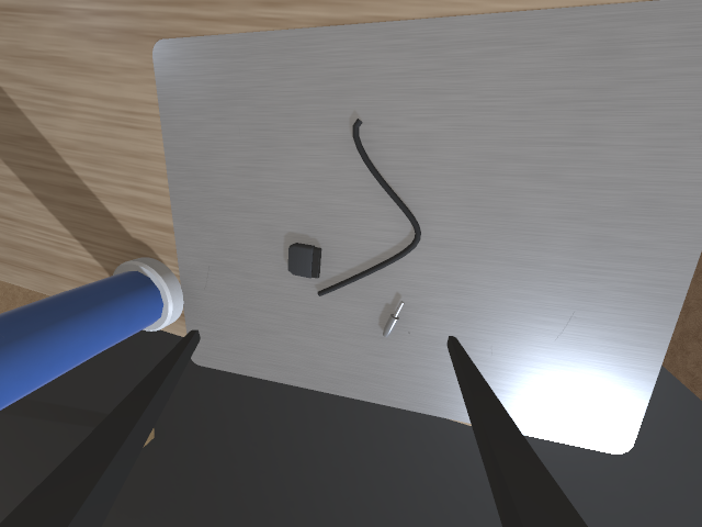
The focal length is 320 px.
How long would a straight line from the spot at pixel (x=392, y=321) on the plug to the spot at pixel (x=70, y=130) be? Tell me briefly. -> I'd say 42.2 cm.
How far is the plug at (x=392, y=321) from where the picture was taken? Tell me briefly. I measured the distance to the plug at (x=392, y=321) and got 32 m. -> About 31.8 cm, going by the photo. Is 32 m a typo?
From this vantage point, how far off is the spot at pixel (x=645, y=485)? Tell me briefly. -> Its depth is about 119.3 cm.
